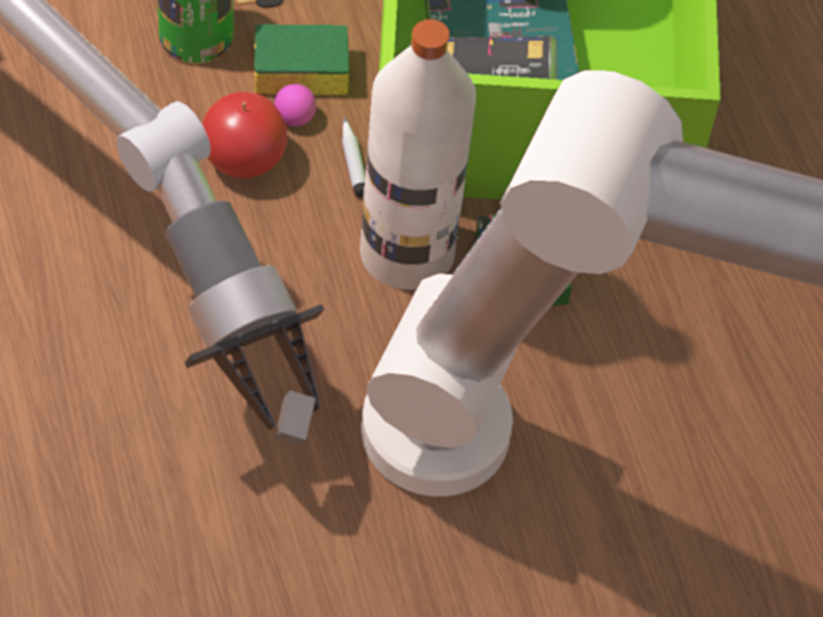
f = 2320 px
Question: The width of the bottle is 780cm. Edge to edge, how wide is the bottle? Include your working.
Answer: 780cm can't be right, so I'll go by the picture.
Distance ≈ 200.4 cm
Edge pixels: (369, 150), (467, 158)
Span in the image = √((467 - 369)² + (158 - 150)²) = 98 px
Physical span = distance · span in the image / focal length = 200.4 · 98 / 2320 = 8.5 cm
